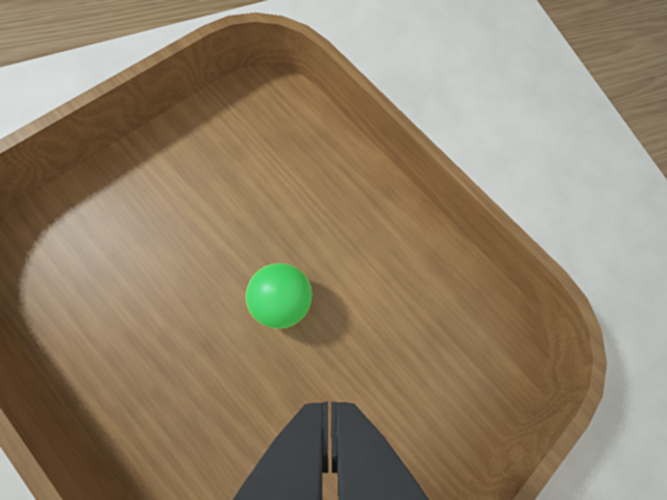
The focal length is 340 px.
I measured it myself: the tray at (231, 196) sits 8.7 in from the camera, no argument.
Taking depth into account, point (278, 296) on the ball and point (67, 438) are 4.9 in apart.
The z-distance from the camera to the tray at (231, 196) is 8.7 in.
